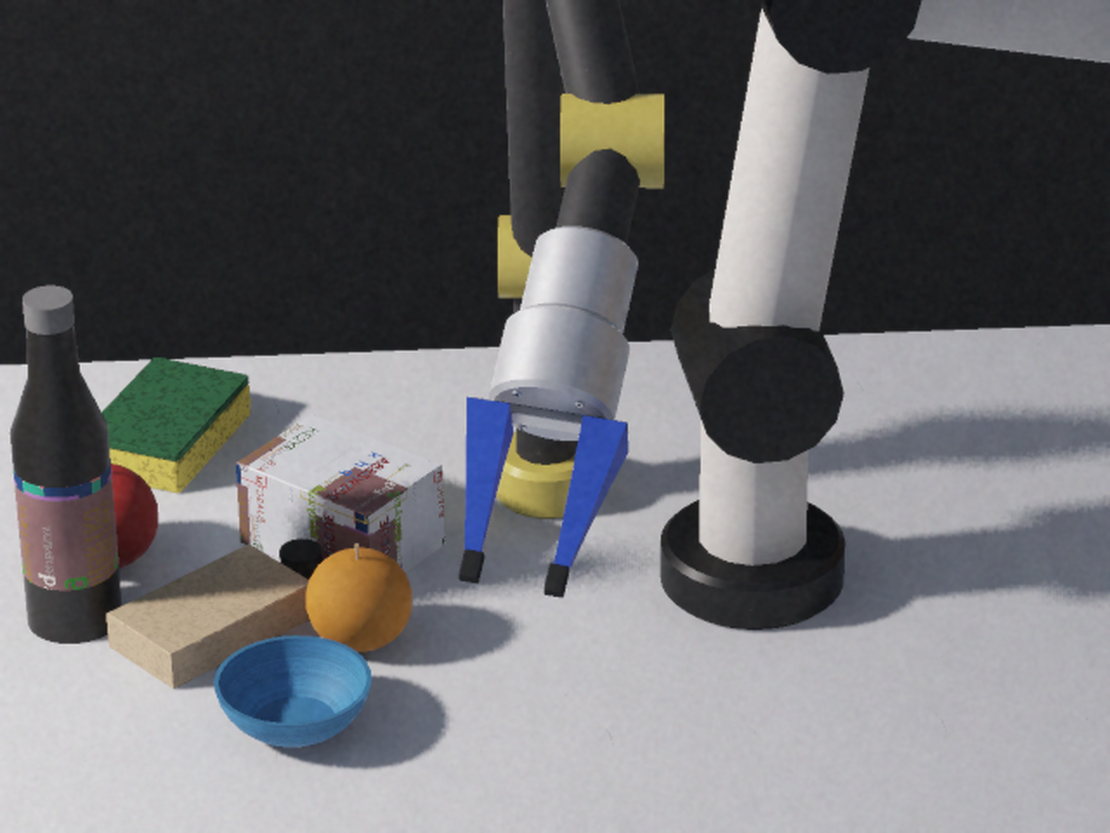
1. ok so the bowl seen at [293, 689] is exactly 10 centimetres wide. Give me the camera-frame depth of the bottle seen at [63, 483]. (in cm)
264
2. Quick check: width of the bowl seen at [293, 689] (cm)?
10
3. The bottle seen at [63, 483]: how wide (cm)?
6
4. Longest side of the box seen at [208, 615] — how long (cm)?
13
